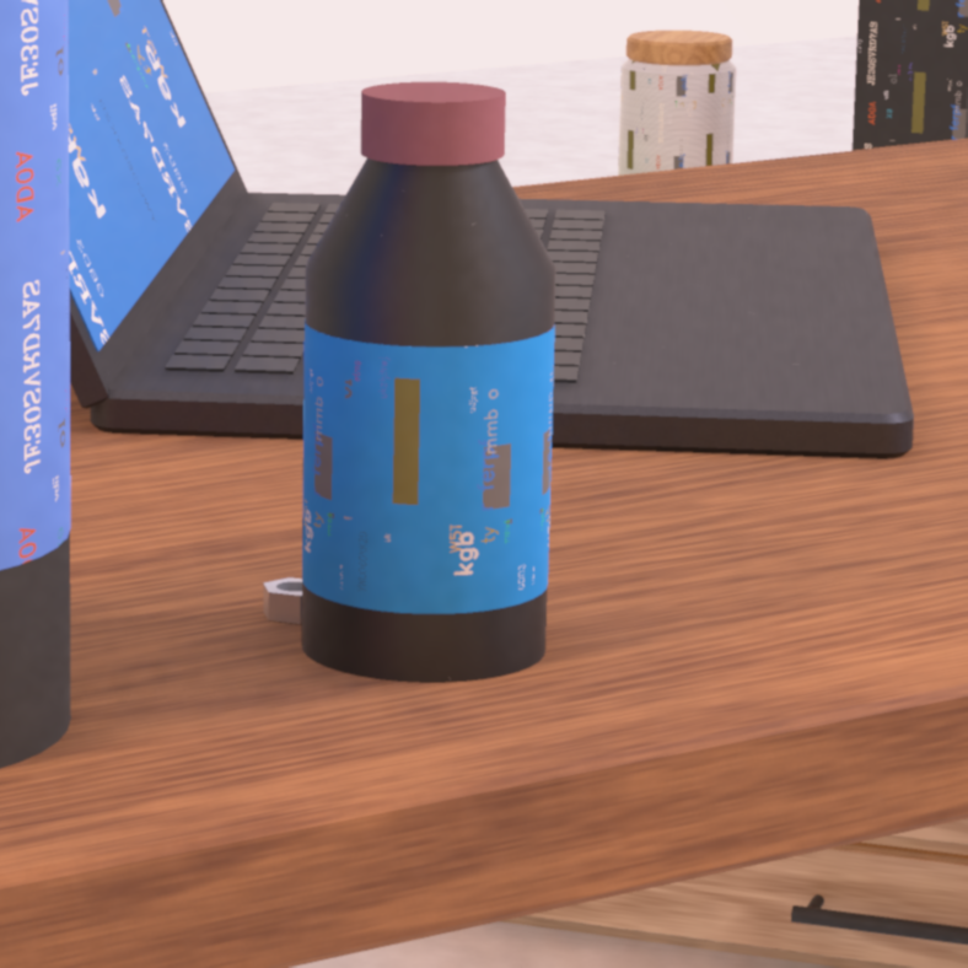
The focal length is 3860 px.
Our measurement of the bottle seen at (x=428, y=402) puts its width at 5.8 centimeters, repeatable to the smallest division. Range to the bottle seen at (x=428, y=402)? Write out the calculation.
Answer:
Actual size = 5.8 cm (from the question)
Edges: (303, 380), (551, 384)
Size in pixels = √((551 − 303)² + (384 − 380)²) = 248 px
Depth = focal length × actual size ÷ size in pixels = 3860 × 5.8 ÷ 248 = 90.3 cm
